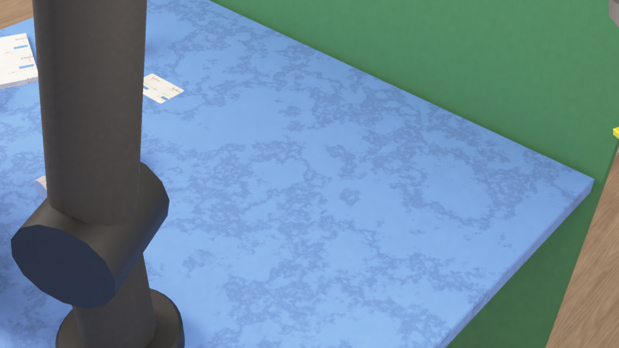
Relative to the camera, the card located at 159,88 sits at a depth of 1.251 metres.
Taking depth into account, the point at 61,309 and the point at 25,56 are 0.626 metres apart.
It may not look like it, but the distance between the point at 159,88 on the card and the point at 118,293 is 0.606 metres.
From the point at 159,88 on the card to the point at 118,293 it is 0.606 metres.
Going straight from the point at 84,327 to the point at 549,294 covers 0.842 metres.
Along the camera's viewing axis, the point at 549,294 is 1.267 metres out.
